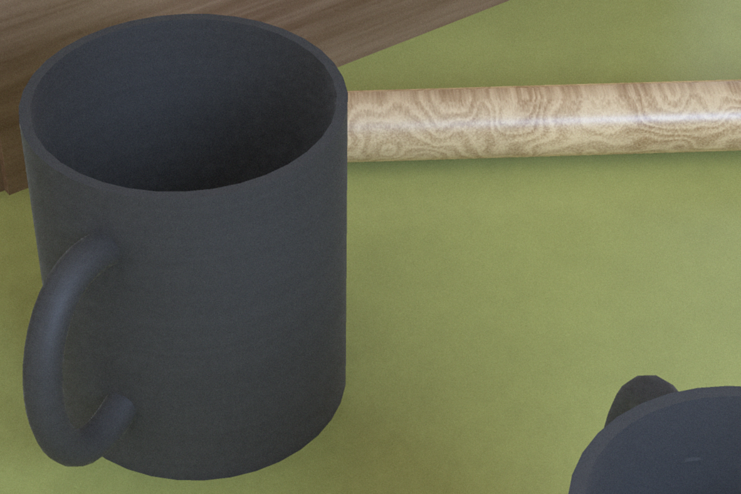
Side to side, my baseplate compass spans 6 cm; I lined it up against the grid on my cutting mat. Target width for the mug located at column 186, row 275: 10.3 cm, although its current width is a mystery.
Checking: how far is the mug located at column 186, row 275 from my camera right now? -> ~42.5 cm
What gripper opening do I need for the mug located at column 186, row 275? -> ~8.4 cm
